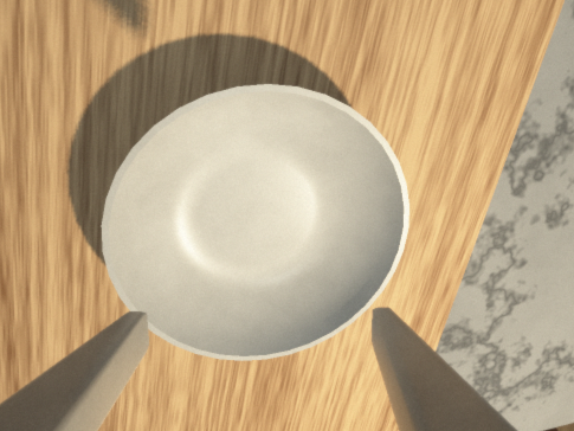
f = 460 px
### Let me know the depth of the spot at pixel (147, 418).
30.1 cm.

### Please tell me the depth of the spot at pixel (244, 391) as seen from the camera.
30.7 cm.

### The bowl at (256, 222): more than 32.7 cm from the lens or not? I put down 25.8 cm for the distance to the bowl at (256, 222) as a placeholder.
Nope.

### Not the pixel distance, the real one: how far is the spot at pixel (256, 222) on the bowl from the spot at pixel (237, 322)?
5.8 cm.

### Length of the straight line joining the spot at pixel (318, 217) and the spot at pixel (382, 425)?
18.9 cm.

